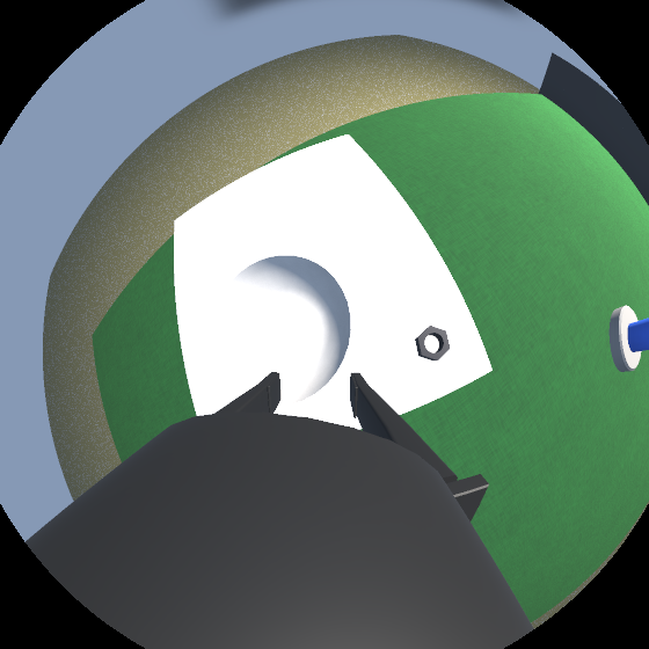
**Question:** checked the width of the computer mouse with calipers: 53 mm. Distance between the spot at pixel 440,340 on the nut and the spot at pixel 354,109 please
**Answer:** 1796 mm

